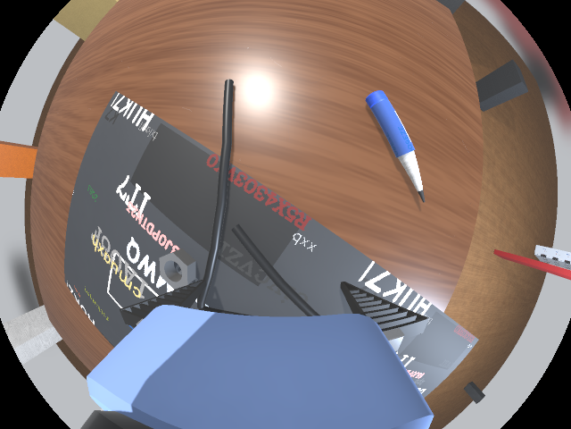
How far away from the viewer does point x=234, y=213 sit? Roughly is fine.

The distance from the camera to point x=234, y=213 is 13 cm.

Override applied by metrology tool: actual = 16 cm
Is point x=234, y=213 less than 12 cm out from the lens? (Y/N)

N

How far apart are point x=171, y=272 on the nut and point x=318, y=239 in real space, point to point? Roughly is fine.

The distance from point x=171, y=272 on the nut to point x=318, y=239 is 14 cm.

